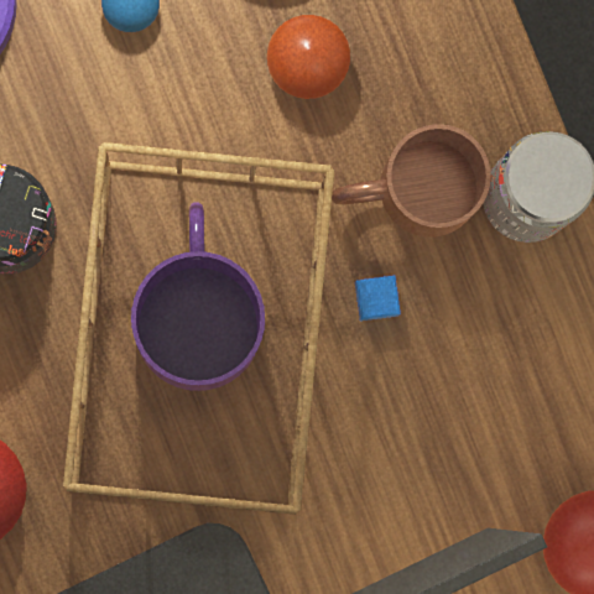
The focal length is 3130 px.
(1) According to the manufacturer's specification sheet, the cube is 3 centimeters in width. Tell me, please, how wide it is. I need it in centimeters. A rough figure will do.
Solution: 3 centimeters
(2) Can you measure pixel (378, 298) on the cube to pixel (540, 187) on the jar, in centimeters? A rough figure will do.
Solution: Around 18 centimeters
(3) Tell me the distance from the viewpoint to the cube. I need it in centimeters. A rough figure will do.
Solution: Around 237 centimeters
